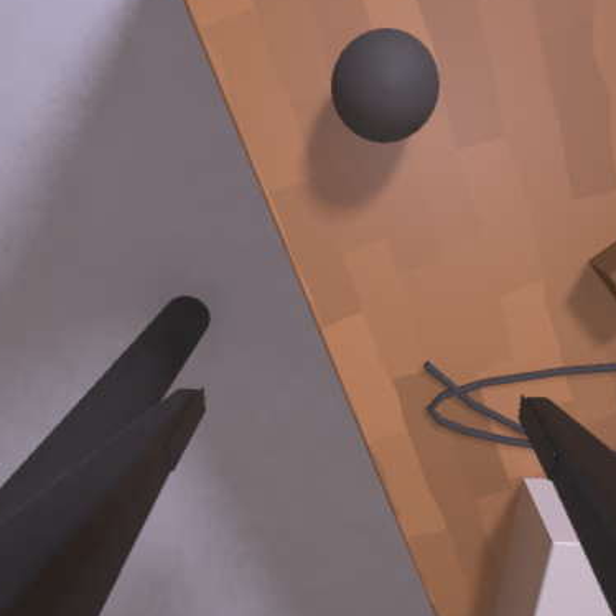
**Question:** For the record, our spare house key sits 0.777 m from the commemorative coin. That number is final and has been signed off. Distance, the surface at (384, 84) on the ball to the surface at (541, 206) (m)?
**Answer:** about 0.104 m

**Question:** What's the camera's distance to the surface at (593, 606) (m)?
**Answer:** about 0.251 m

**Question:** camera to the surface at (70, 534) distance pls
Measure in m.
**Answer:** about 0.087 m

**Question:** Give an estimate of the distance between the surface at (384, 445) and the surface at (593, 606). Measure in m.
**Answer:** about 0.134 m

